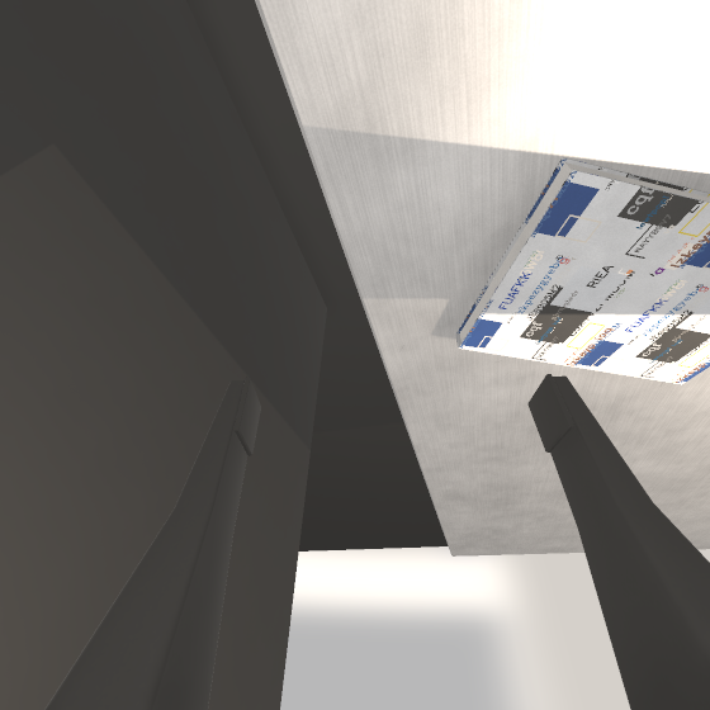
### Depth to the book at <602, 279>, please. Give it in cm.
19

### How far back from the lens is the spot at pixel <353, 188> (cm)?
17

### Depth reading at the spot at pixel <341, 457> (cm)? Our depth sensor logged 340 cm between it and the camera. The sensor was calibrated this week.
340

